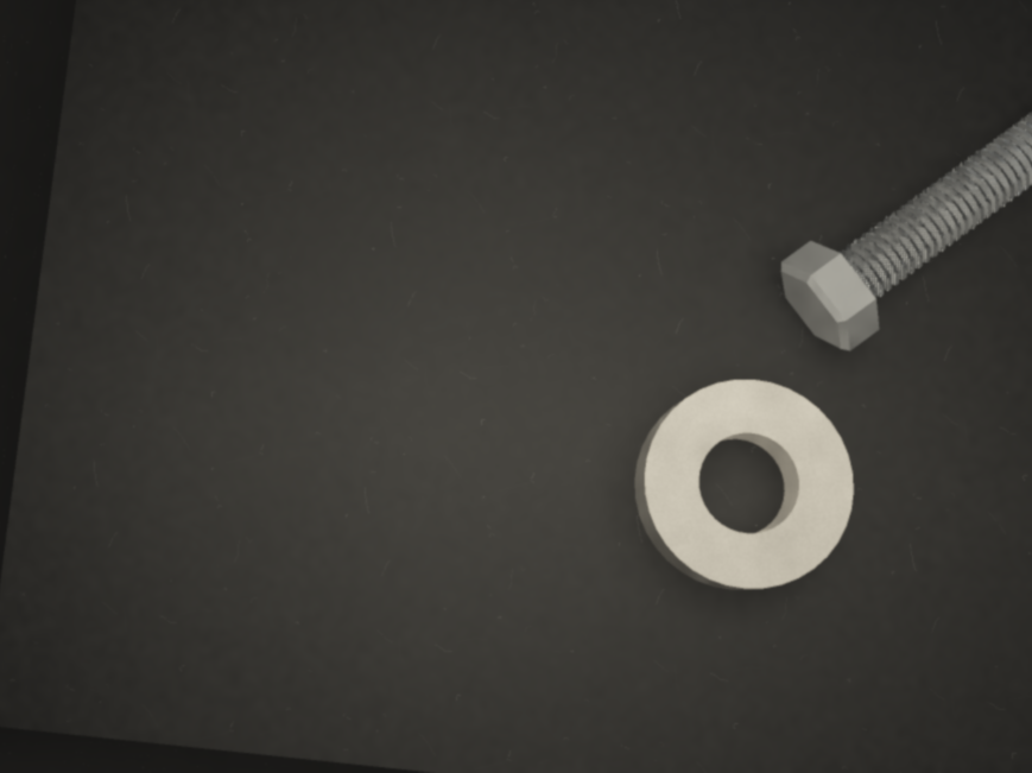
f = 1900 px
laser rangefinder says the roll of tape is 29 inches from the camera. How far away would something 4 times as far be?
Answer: 116 inches
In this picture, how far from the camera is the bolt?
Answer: about 29.4 inches
